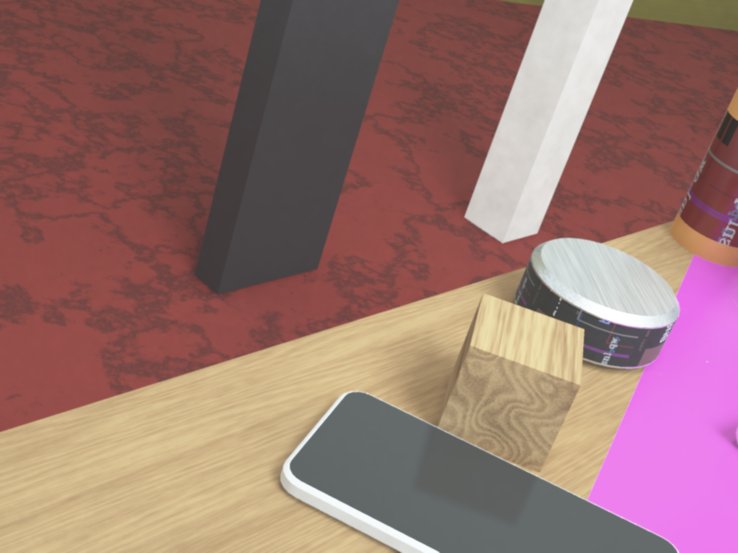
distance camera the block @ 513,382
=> 18.4 inches
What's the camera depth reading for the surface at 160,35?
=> 110.8 inches
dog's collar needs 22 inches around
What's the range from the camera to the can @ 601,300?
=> 22.4 inches
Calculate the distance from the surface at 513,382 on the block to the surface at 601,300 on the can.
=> 4.7 inches
